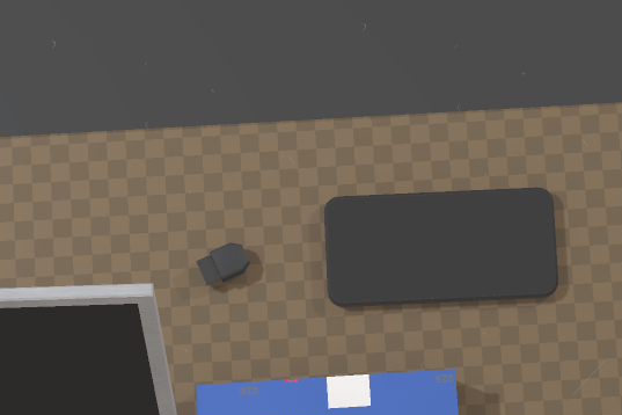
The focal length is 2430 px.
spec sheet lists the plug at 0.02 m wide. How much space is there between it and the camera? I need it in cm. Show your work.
Physical size ~ 2.0 cm (your figure)
Edges: (217, 248), (230, 279)
Apparent size = sqrt((230 - 217)**2 + (279 - 248)**2) = 34 px
Distance = focal length * physical size / apparent size = 2430 * 2.0 / 34 = 142.9 cm
